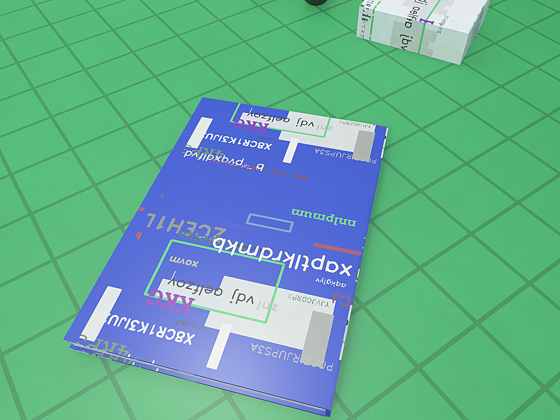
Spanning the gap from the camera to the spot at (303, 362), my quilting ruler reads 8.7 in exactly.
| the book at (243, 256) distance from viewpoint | 10.1 in |
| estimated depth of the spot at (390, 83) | 14.1 in |
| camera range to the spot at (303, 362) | 8.7 in |
